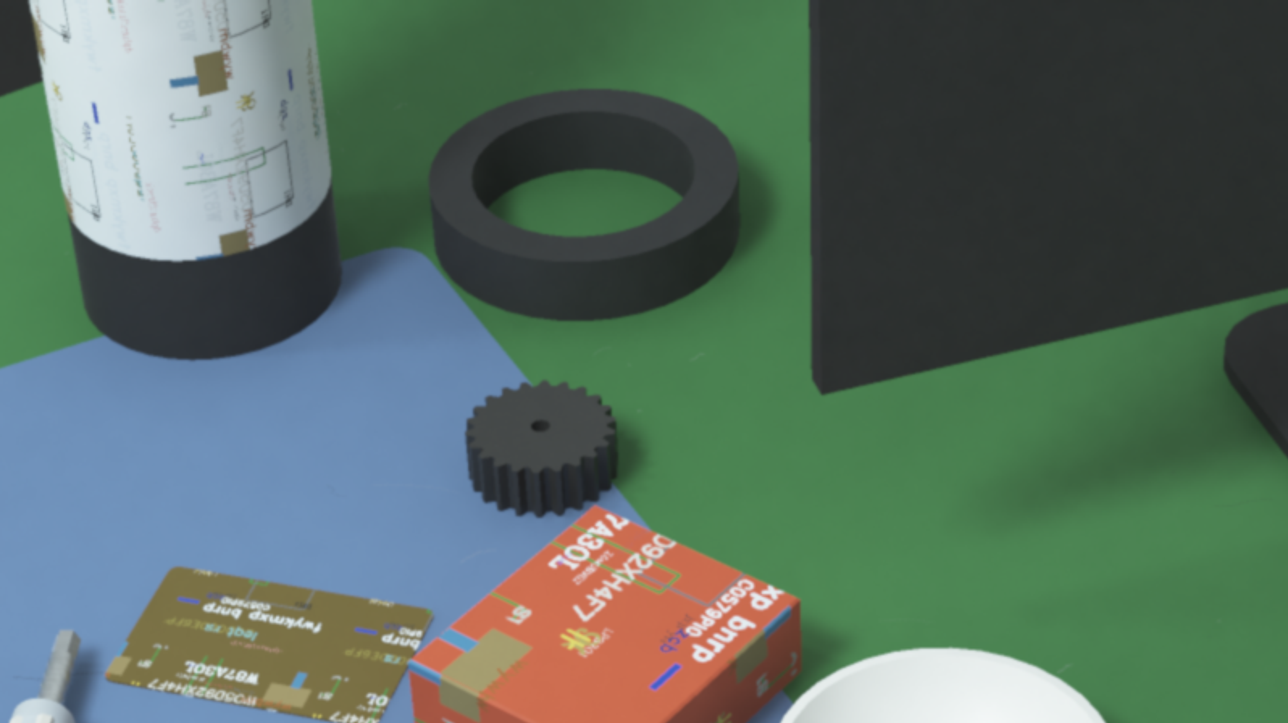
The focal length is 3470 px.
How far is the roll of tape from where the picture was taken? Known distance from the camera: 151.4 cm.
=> 151.4 cm
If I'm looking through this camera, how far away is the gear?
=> 142.7 cm
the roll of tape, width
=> 13.7 cm
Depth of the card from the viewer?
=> 137.5 cm
